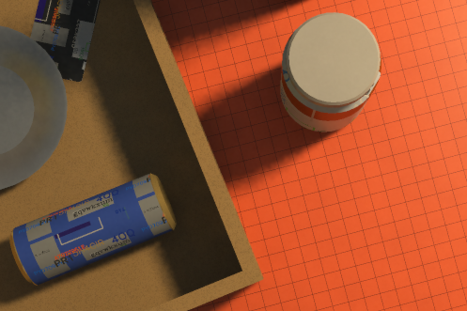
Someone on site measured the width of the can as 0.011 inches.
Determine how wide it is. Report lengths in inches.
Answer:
It looks closer to 2 inches, so I'd double-check that 0.011 inches.
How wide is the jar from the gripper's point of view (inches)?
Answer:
2.9 inches
